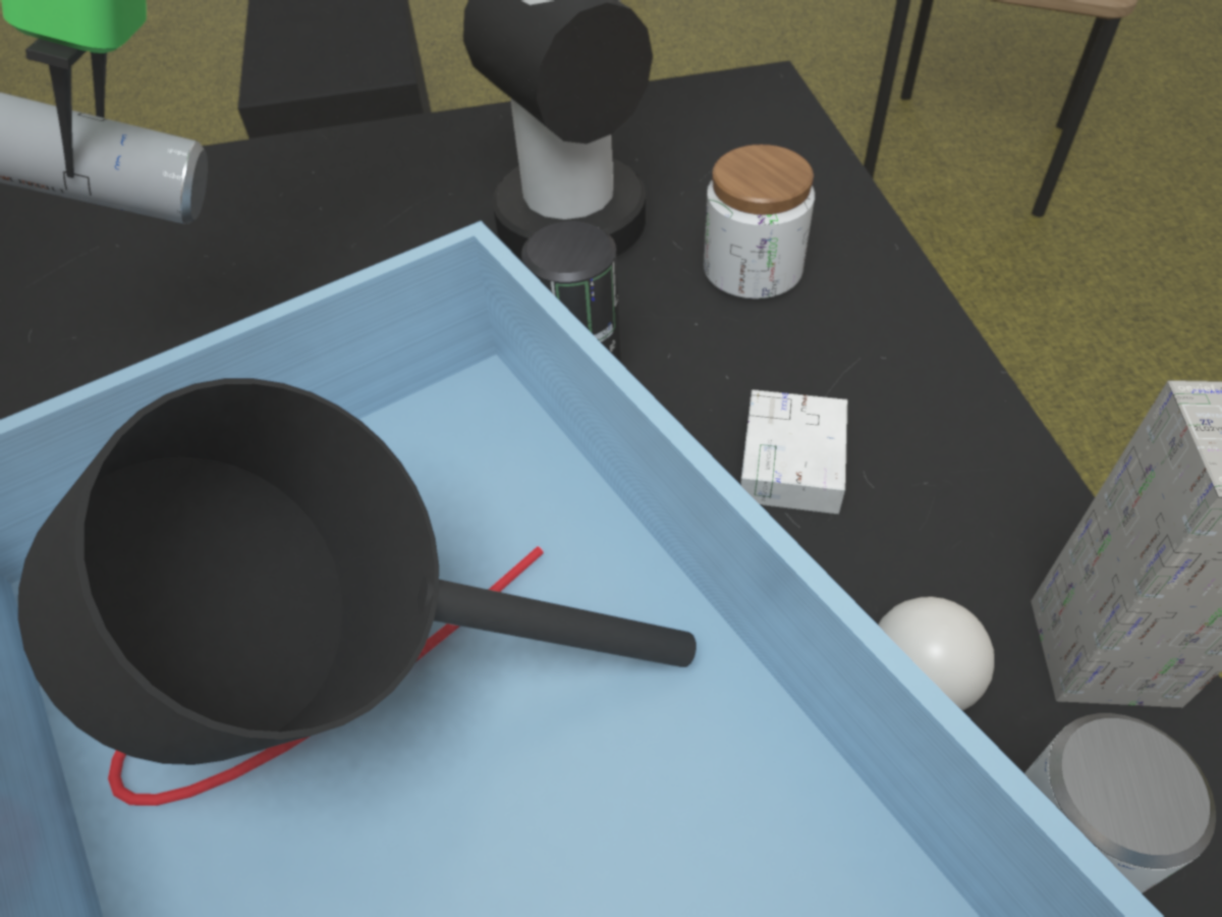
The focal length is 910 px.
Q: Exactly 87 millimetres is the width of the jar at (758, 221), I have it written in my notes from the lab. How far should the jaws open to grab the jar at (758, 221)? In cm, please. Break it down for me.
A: Actual size = 8.7 cm (given)
So the width is 8.7 cm.
